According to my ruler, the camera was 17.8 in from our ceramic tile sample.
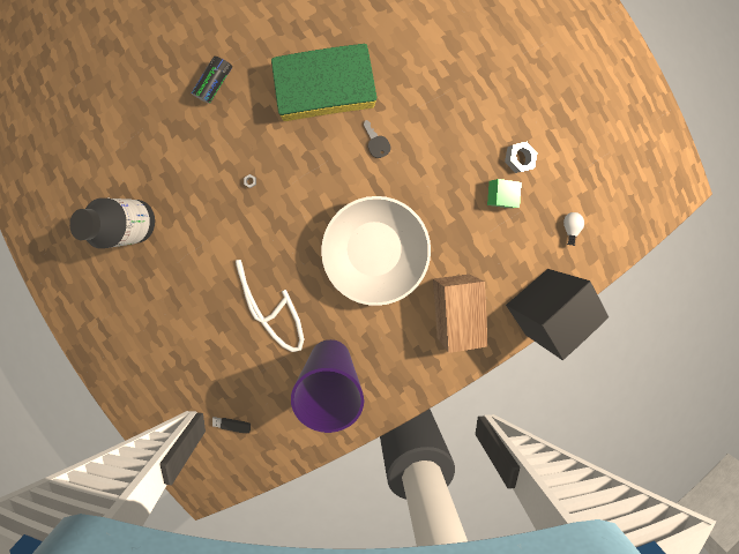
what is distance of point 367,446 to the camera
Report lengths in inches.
54.5
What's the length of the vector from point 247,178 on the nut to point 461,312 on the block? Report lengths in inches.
10.6
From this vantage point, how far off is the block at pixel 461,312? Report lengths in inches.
15.9
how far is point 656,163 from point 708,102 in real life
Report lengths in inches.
63.1
